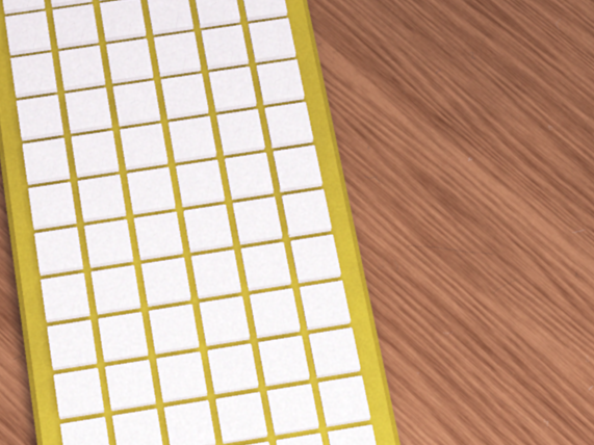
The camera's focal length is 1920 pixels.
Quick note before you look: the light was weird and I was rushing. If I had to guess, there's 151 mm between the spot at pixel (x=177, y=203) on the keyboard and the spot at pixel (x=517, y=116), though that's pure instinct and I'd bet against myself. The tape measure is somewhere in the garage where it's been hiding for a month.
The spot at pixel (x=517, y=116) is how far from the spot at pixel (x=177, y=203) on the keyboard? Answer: I'd say 143 mm.
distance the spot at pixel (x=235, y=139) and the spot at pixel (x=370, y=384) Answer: It's about 110 mm.
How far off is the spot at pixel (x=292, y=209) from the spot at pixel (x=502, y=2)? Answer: Estimated: 135 mm.
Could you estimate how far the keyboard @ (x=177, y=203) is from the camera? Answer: Roughly 733 mm.
